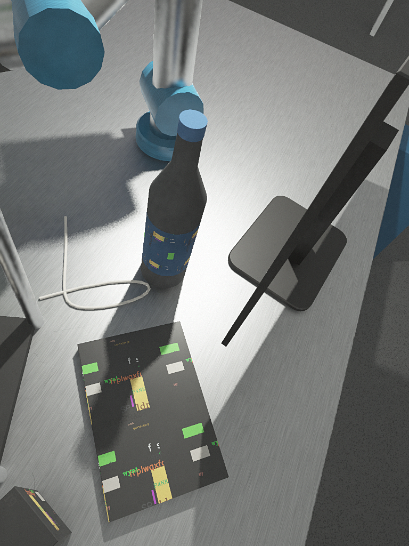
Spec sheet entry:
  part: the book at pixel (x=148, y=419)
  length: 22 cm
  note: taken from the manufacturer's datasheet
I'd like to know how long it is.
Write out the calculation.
Actual size = 22.0 cm (your figure)
Answer: 22.0 cm
